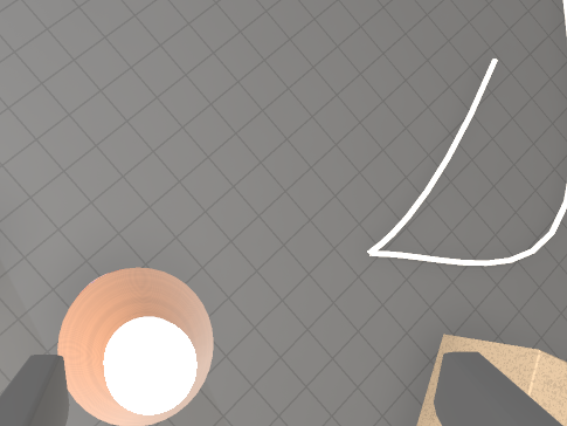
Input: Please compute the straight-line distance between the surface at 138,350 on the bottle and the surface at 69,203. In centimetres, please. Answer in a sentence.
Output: It comes to 18.9 cm.
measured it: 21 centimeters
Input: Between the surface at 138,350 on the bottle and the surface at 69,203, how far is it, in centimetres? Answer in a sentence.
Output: You said it's 21 cm.
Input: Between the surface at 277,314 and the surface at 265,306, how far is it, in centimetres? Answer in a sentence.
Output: It comes to 1.1 cm.
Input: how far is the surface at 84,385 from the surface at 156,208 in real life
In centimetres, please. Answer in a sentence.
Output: It comes to 18.3 cm.
